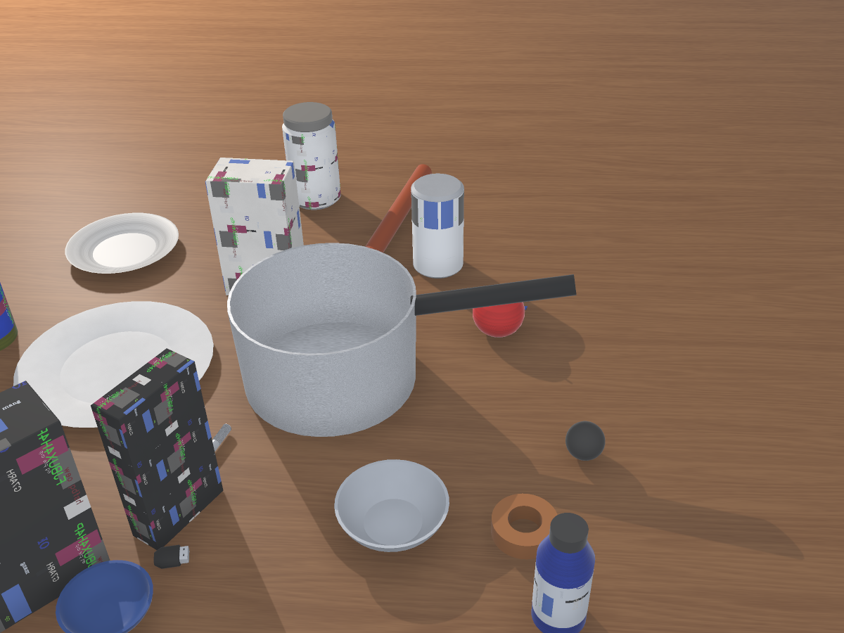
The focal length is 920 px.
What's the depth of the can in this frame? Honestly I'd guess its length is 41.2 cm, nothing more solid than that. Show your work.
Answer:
Actual span ≈ 13.3 cm
Edge pixels: (437, 174), (437, 278)
Span in pixels = 278 - 174 = 104 px
Distance = focal length · actual span / span in pixels = 920 · 13.3 / 104 = 117.7 cm
